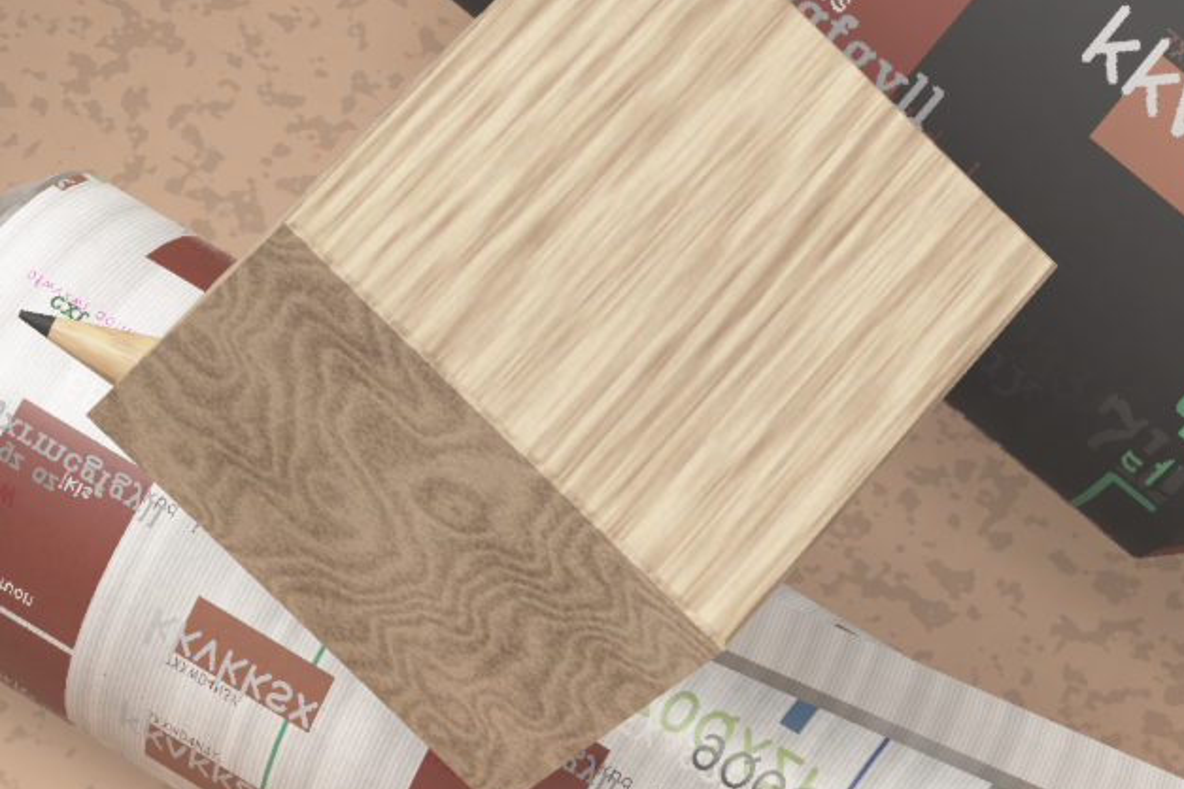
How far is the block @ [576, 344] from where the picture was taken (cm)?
66
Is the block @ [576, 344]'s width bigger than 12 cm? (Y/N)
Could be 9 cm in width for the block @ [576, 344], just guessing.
N
